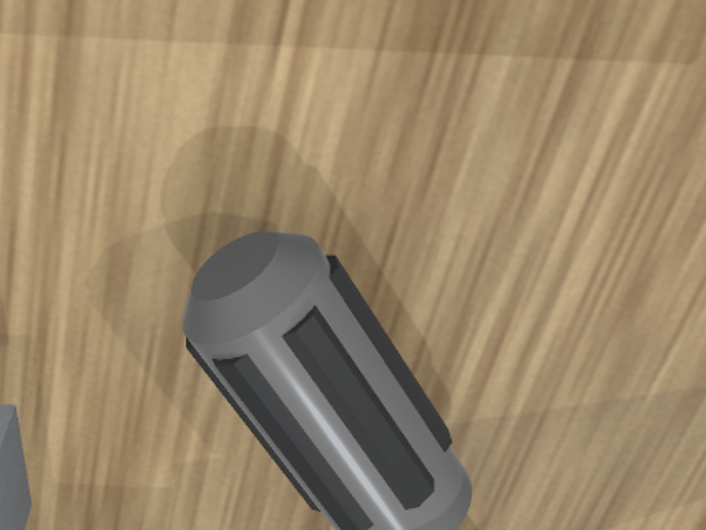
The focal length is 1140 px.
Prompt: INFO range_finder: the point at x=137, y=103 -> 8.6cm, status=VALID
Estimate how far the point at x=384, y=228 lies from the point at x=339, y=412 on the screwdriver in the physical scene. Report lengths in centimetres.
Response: 1.6

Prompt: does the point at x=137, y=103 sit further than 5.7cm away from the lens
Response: yes

